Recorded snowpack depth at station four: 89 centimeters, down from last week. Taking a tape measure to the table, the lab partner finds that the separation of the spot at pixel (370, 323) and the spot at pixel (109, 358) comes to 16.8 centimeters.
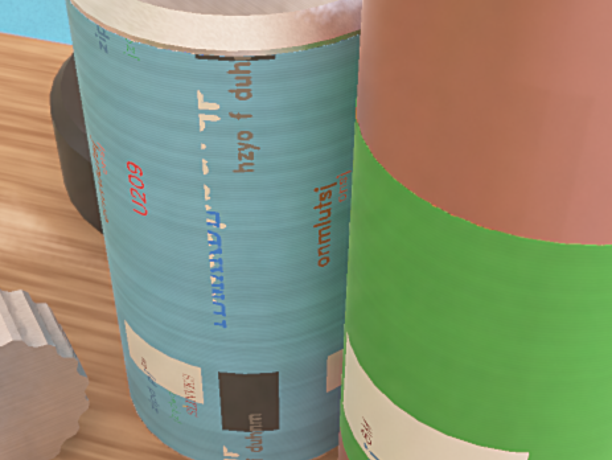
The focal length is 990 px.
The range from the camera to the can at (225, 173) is 24.1 centimeters.
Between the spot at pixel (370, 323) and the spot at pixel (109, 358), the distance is 16.8 centimeters.
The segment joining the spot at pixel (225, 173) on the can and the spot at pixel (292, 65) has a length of 3.4 centimeters.
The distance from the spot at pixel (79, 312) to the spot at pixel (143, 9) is 18.5 centimeters.
